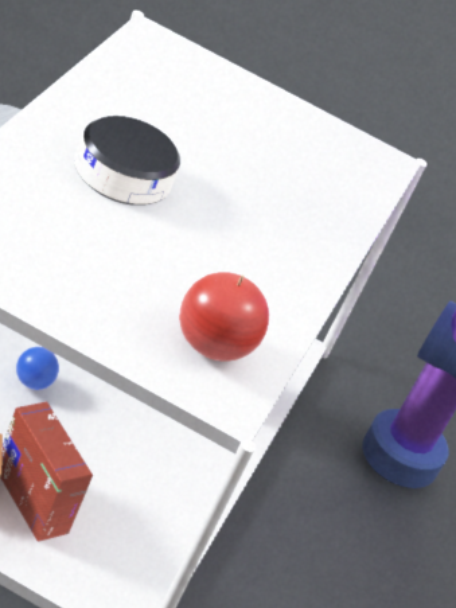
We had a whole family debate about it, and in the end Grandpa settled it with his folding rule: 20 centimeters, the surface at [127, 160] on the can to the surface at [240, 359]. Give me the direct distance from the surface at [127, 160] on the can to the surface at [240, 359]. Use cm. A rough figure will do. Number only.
20
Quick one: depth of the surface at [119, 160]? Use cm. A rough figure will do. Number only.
122
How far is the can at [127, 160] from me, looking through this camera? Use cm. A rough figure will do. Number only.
123
